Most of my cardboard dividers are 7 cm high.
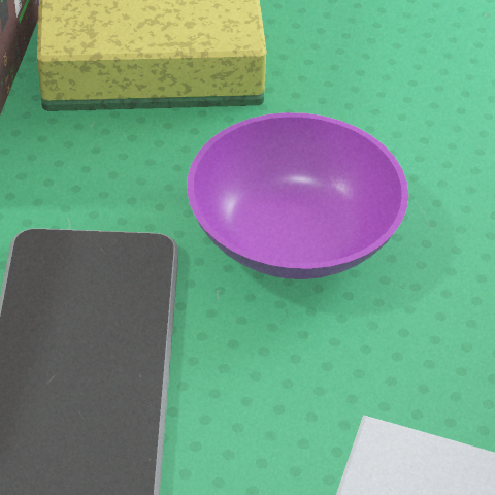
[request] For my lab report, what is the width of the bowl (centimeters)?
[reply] It's about 9.6 cm across.
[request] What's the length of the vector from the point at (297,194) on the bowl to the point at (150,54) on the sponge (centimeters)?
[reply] That's roughly 9.9 cm.
